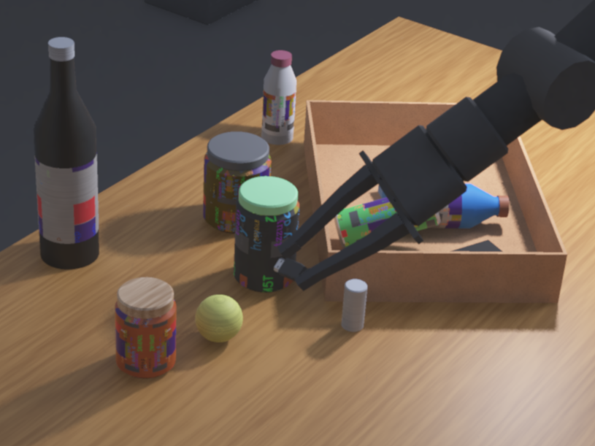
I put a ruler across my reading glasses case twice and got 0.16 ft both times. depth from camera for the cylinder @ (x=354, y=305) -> About 5.5 ft
